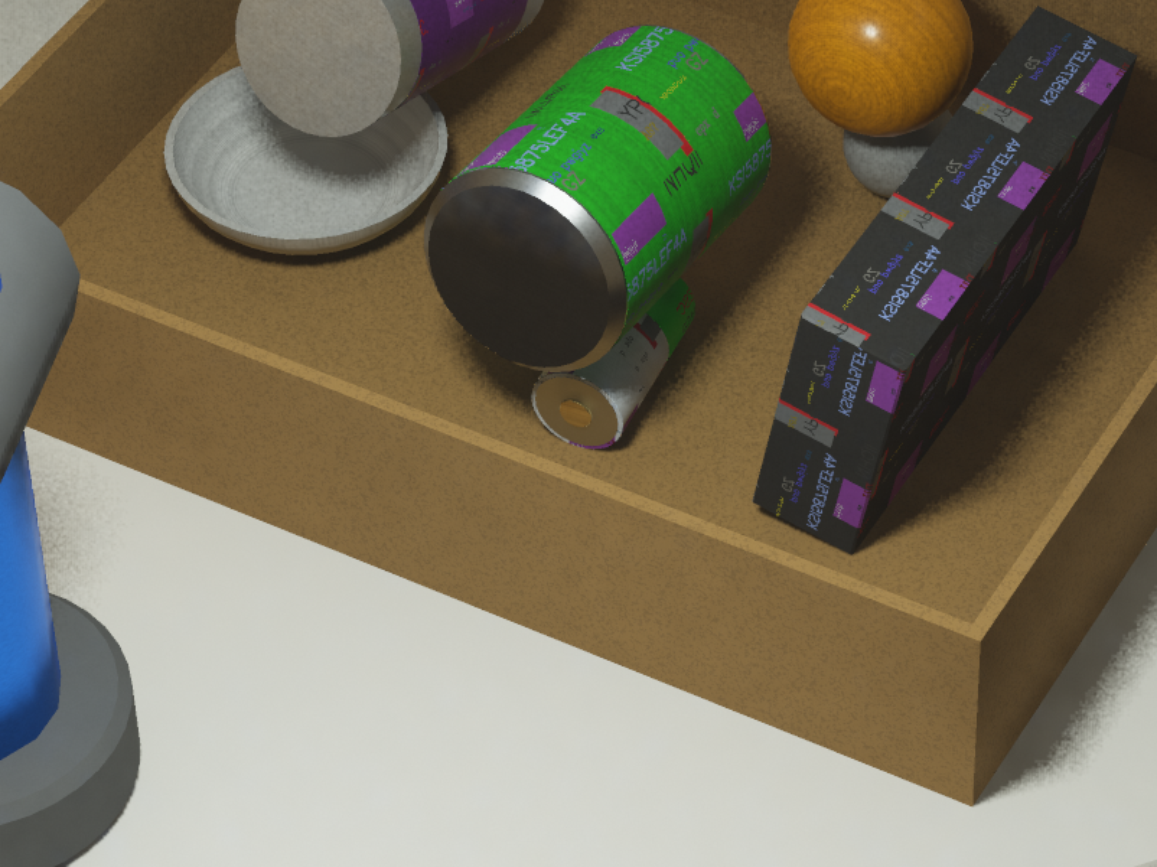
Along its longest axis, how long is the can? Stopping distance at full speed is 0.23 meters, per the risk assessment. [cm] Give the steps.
Distance from the camera ≈ 153.6 cm
Endpoints: (465, 329), (731, 63)
Span in pixels = √((731 − 465)² + (329 − 63)²) = 376 px
Focal length ≈ 4730 px
True span = distance from the camera × span in pixels / focal length = 153.6 × 376 / 4730 = 12.2 cm
